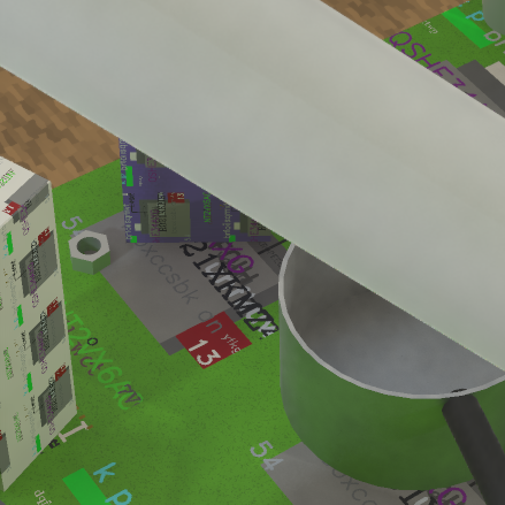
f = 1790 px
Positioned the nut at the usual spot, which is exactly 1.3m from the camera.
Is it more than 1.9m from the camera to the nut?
No.
